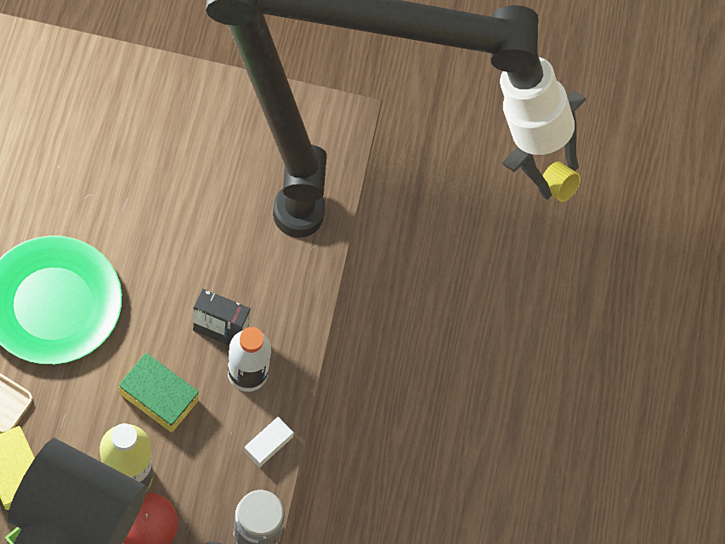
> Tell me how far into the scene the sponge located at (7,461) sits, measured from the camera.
2.14 meters
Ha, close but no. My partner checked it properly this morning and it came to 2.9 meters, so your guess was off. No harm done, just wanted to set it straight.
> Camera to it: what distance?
2.9 meters
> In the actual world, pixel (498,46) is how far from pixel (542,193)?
0.41 meters
